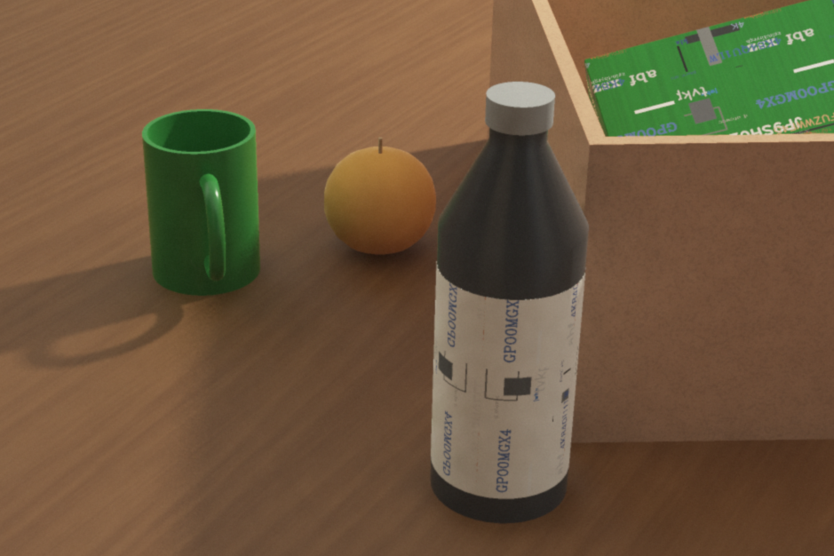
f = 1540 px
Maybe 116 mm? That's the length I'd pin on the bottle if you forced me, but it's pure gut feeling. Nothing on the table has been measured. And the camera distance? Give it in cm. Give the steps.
Physical size ~ 21.5 cm
Edge pixels: (500, 523), (519, 82)
Size in pixels = sqrt((519 - 500)**2 + (523 - 82)**2) = 441 px
Depth = focal length * physical size / size in pixels = 1540 * 21.5 / 441 = 75.1 cm
